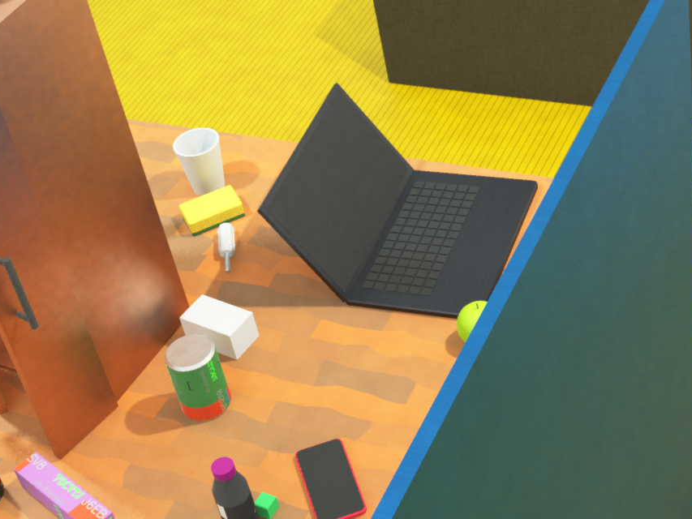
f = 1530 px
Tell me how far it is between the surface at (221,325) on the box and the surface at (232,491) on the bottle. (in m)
0.38

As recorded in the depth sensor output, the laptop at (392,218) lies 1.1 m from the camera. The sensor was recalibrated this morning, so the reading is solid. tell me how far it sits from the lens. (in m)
1.1

